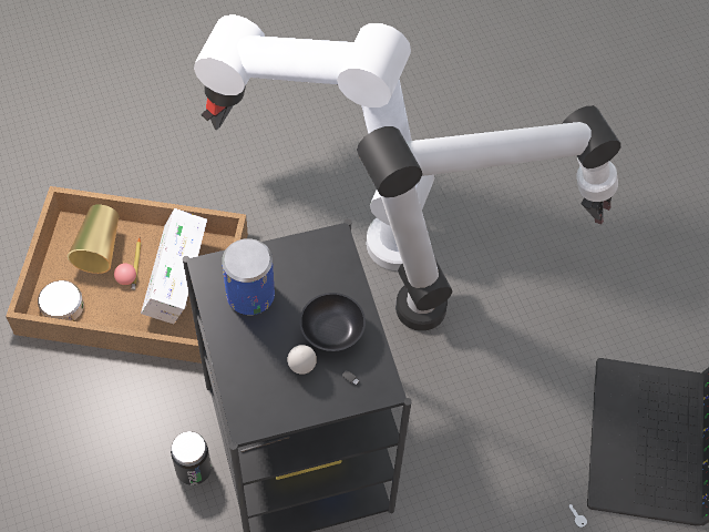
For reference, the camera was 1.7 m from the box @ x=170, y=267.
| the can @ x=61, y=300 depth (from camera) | 1.7 m |
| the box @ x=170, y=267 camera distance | 1.7 m |
